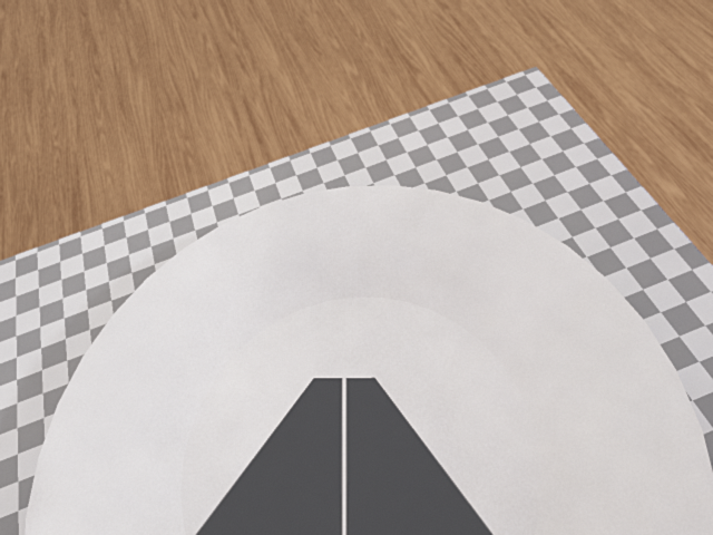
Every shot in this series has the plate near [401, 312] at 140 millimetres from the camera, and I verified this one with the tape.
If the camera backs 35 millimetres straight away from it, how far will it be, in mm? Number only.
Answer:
175
